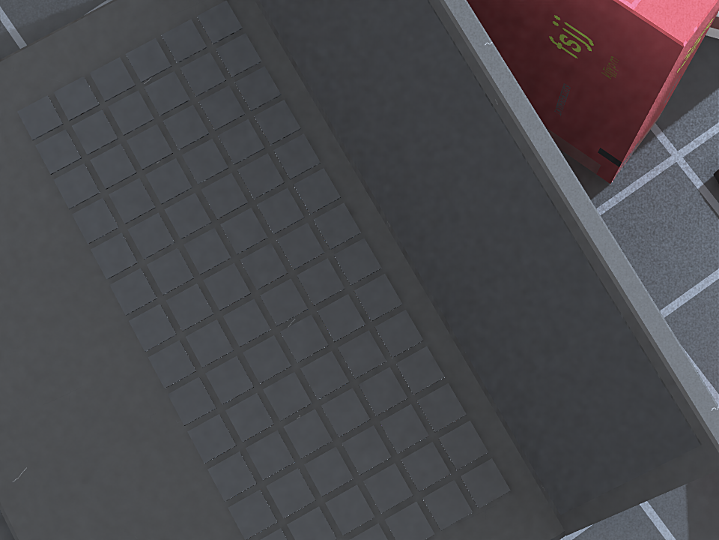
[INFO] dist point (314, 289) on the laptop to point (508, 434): 108 mm
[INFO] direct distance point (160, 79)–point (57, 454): 178 mm
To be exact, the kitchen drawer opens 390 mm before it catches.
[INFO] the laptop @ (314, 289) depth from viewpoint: 630 mm
